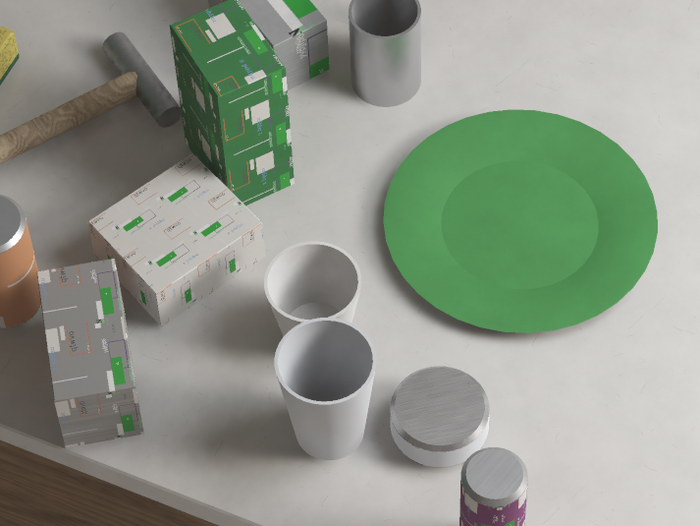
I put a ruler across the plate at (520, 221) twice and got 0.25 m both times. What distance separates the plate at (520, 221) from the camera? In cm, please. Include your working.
Real size = 25.0 cm (as stated)
Edges: (384, 214), (657, 228)
Size in the image = √((657 − 384)² + (228 − 214)²) = 273 px
Focal length ≈ 2320 px
Distance from the camera = focal length × real size ÷ size in the image = 2320 × 25.0 ÷ 273 = 212.5 cm
